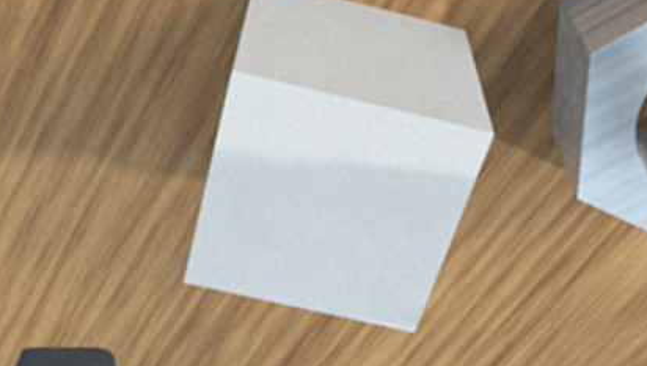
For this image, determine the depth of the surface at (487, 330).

It's 5.6 inches away.

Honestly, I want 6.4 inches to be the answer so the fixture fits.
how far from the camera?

The surface at (487, 330) sits about 5.6 inches away.

